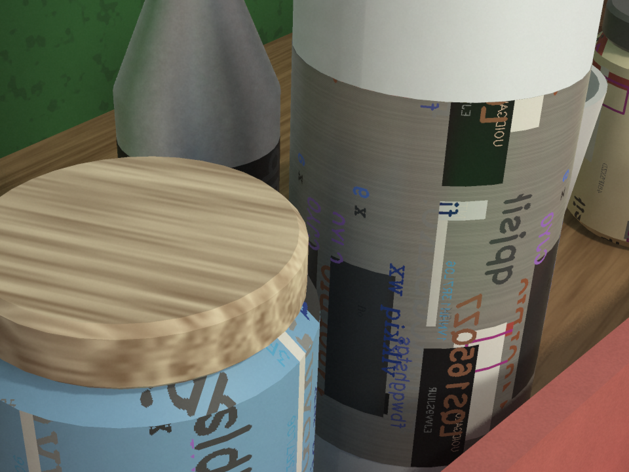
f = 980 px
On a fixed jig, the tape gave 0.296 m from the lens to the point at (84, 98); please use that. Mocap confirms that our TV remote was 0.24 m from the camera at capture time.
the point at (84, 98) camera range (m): 0.296
